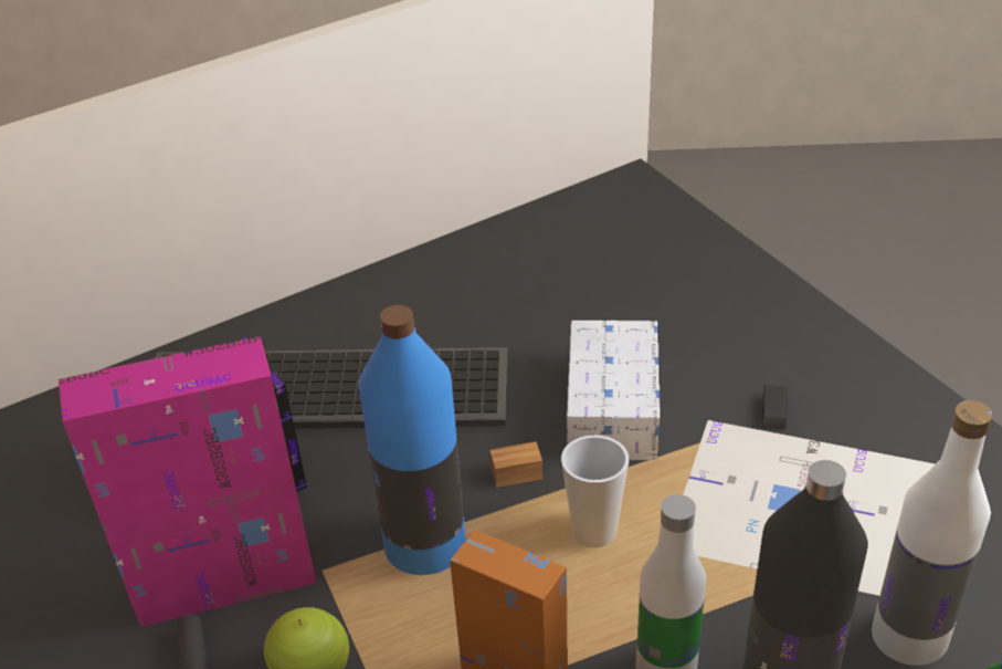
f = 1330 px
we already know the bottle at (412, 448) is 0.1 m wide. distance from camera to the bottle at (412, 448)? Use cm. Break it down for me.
Actual size ≈ 10.0 cm, as given
Opposite edges: (367, 446), (455, 433)
Size in pixels = √((455 - 367)² + (446 - 433)²) = 89 px
Distance from the camera = focal length × actual size / size in pixels = 1330 × 10.0 / 89 = 149.4 cm
